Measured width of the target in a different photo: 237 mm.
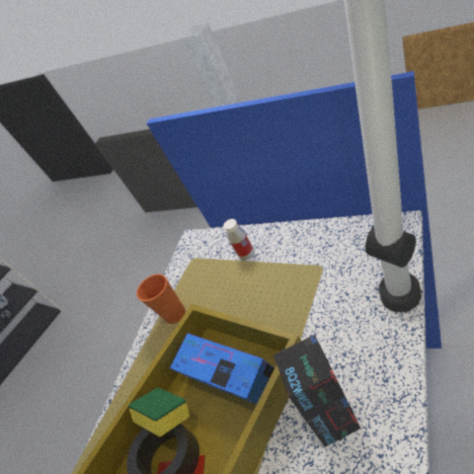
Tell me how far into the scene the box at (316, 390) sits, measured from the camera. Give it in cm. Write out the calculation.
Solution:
Physical size ≈ 6.7 cm
Opposite edges: (293, 403), (337, 381)
Size in pixels = √((337 - 293)² + (403 - 381)²) = 49 px
Focal length ≈ 440 px
Depth = focal length × physical size / size in pixels = 440 × 6.7 / 49 = 60.2 cm
